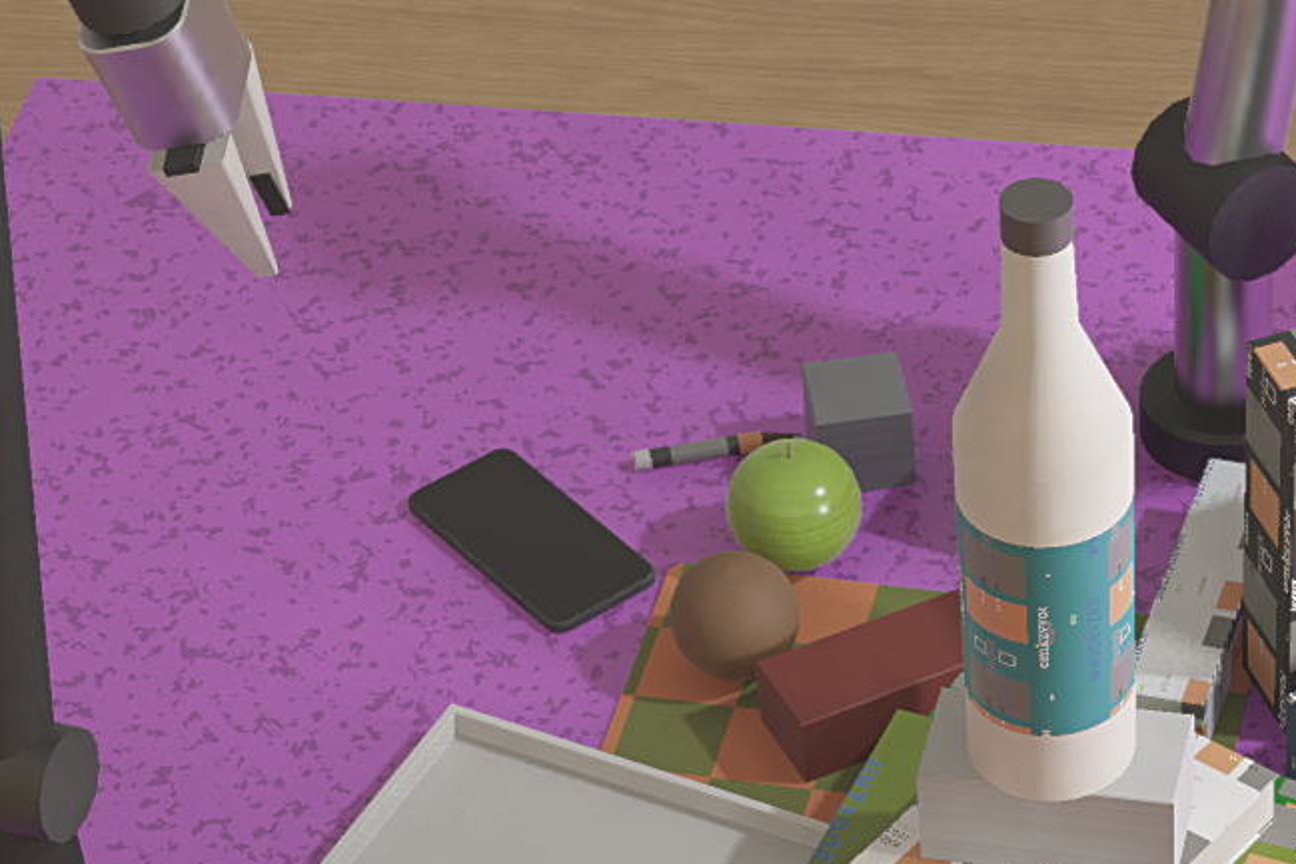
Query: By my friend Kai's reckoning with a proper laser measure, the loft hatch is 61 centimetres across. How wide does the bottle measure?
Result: 7 centimetres
